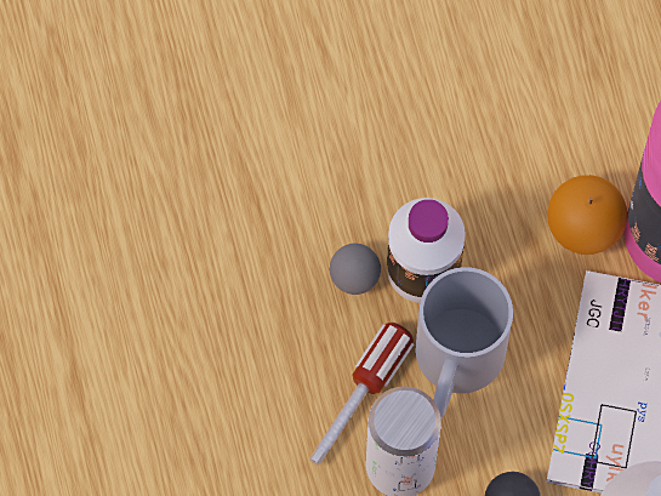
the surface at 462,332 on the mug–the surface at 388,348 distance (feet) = 0.2
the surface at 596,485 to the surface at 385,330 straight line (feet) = 0.7
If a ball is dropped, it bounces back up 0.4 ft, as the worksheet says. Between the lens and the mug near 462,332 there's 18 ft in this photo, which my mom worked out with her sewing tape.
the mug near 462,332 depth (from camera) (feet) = 18
